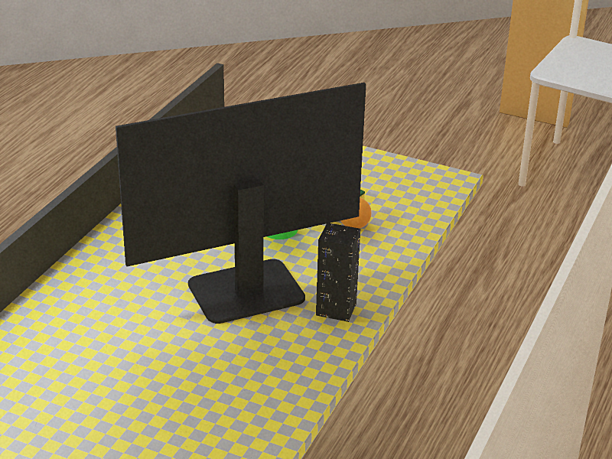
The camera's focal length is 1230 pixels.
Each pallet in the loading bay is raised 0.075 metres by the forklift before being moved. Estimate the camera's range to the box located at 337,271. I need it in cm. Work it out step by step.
Actual span ≈ 20.2 cm
Edge pixels: (334, 318), (340, 225)
Apparent span = √((340 − 334)² + (318 − 225)²) = 93 px
Distance from the camera = focal length × actual span / apparent span = 1230 × 20.2 / 93 = 267.2 cm
